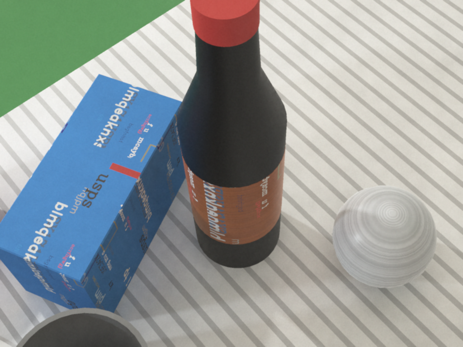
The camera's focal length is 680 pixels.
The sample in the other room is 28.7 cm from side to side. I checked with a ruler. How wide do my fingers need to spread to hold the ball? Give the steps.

Depth ≈ 43.2 cm
Endpoints: (332, 236), (436, 236)
Span in the image = 436 - 332 = 104 px
True span = depth · span in the image / focal length = 43.2 · 104 / 680 = 6.6 cm
